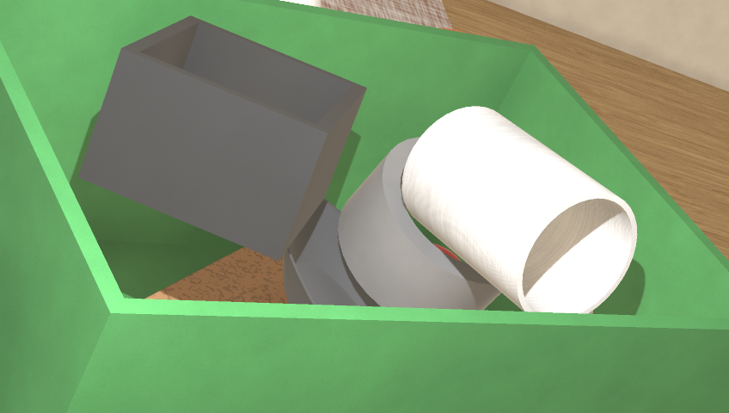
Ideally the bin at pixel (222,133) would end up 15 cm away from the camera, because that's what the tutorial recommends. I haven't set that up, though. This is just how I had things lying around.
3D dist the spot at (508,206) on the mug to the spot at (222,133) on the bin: 14.4 cm.
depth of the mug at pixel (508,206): 70.9 cm.
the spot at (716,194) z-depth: 326.8 cm.
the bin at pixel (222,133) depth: 65.9 cm.
